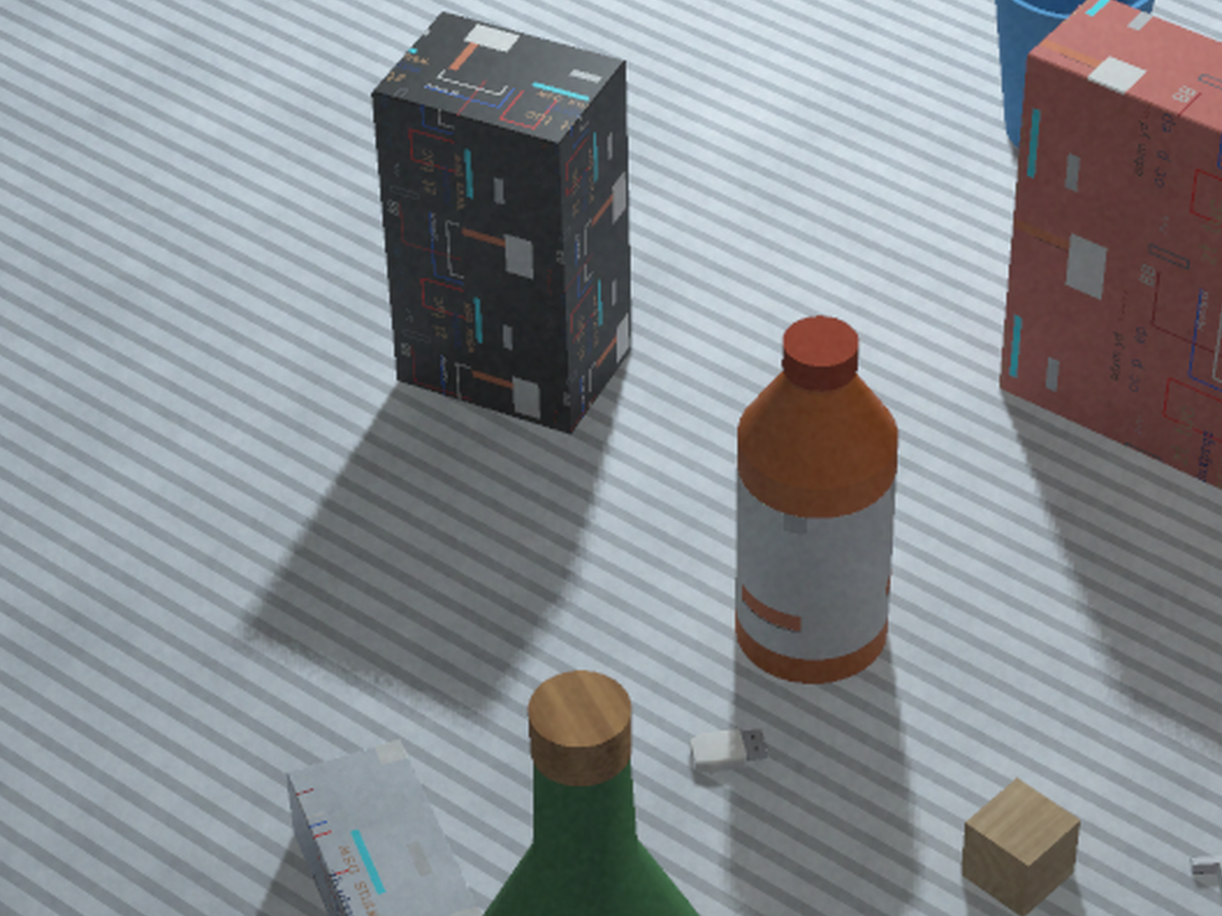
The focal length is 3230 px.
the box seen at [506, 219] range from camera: 1.4 metres
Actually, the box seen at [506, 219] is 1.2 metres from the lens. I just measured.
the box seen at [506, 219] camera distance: 1.2 metres
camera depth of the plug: 1.1 metres
